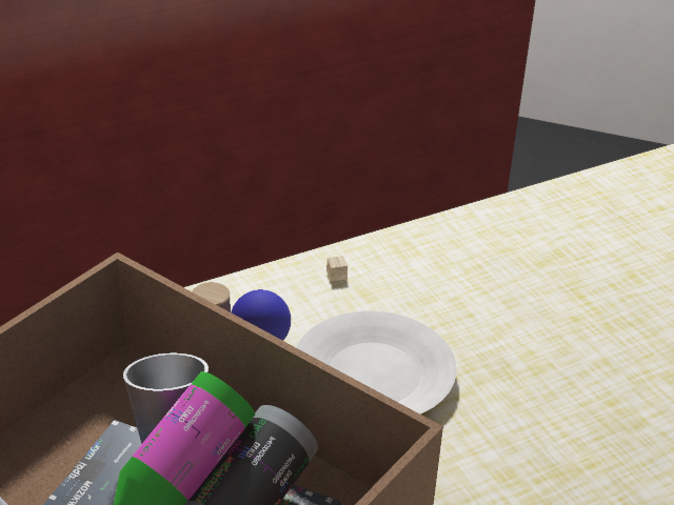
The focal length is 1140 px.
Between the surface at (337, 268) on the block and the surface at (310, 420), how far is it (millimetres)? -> About 281 millimetres
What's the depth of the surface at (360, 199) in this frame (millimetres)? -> About 1894 millimetres
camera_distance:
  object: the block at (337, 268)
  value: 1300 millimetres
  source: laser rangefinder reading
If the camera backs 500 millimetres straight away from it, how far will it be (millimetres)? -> 1800 millimetres
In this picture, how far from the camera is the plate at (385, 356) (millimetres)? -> About 1203 millimetres
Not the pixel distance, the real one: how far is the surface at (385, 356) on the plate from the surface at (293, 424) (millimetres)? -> About 259 millimetres
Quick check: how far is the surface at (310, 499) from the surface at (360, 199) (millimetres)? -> About 892 millimetres
